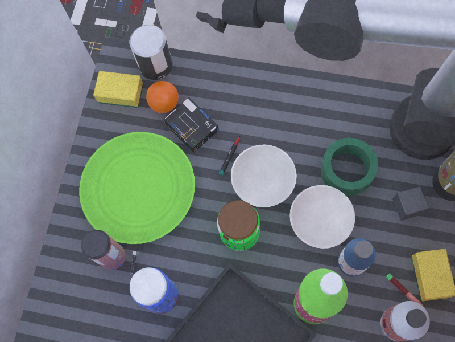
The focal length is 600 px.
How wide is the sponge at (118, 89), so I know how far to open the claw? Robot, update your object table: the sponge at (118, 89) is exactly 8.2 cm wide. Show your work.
Actual span = 8.2 cm (given)
There's nothing to calculate: the width is 8.2 cm.
